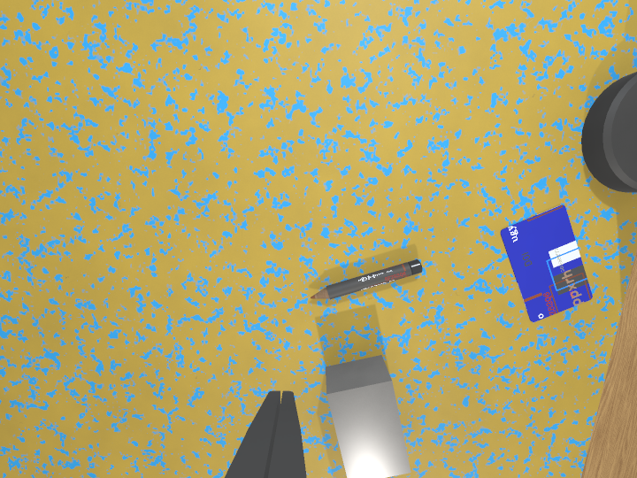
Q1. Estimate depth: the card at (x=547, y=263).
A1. 23.7cm

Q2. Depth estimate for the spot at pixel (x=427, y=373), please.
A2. 25.2cm

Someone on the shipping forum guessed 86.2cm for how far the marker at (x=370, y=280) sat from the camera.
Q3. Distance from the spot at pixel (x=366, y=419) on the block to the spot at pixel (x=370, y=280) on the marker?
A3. 10.4cm

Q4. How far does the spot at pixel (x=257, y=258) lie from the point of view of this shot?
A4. 23.6cm

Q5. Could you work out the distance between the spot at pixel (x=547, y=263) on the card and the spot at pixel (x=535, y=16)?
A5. 18.6cm

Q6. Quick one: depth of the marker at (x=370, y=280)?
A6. 22.8cm

